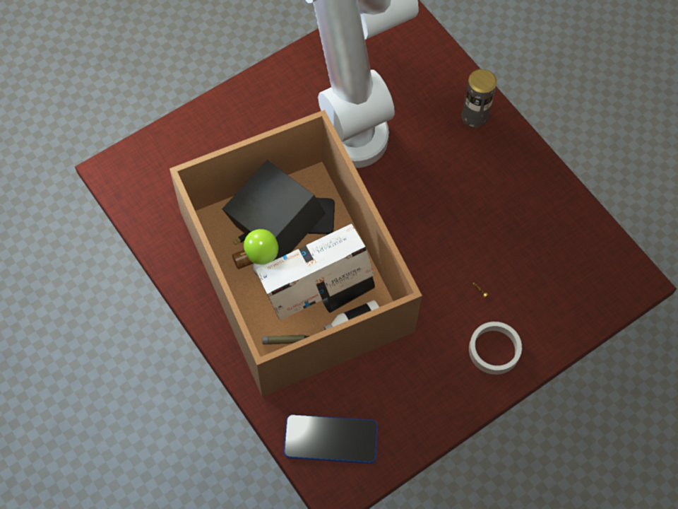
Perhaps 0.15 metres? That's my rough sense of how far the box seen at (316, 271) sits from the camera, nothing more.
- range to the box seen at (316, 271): 1.94 metres
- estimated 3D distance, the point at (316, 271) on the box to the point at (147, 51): 1.47 metres
